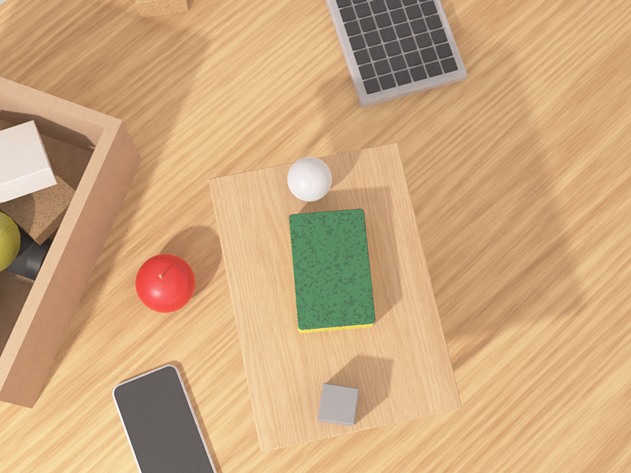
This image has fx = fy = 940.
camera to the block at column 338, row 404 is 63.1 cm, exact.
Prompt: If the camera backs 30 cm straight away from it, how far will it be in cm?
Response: 93.1 cm

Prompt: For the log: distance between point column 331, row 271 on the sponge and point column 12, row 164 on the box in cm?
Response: ~26.6 cm

